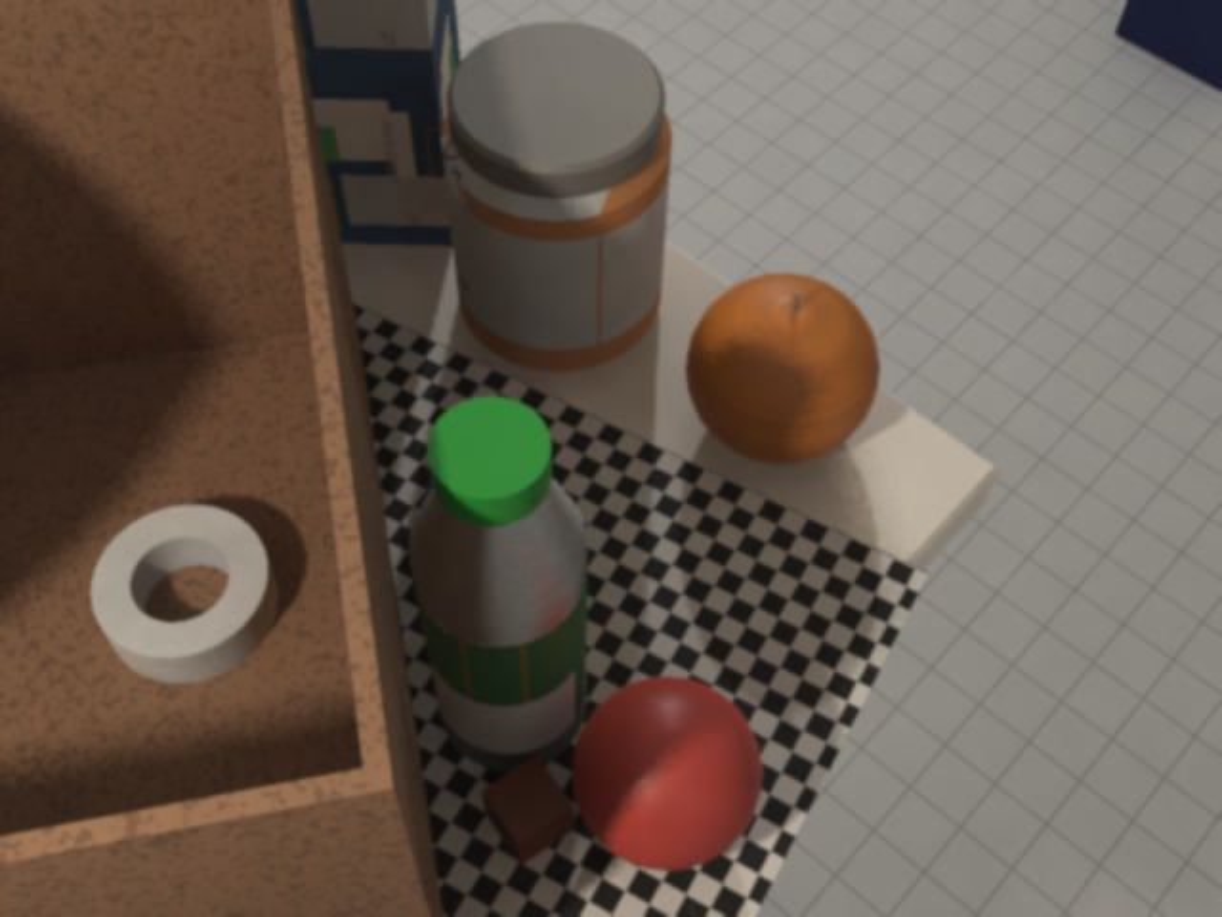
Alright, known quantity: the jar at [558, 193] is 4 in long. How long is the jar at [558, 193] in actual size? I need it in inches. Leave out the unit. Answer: 4
